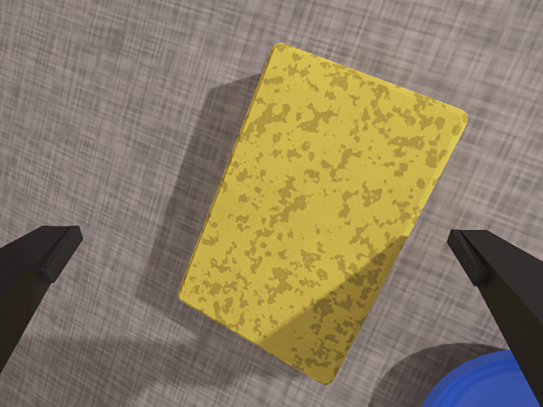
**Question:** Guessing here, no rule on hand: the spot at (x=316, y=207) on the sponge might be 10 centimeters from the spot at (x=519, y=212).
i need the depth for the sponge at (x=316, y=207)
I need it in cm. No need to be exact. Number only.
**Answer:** 13

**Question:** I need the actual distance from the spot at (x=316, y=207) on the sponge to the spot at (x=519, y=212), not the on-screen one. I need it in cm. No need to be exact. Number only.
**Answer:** 7

